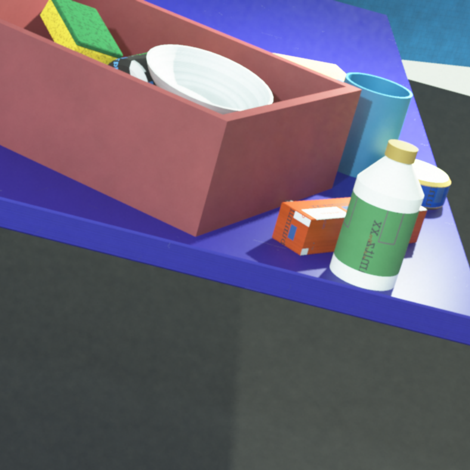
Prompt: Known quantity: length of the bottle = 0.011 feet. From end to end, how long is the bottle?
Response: 0.011 feet can't be right. It looks like about 0.5 feet.

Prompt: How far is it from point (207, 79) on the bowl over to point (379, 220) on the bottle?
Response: 1 foot.

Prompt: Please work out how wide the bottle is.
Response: 0.2 feet.

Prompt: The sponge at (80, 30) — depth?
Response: 5.3 feet.

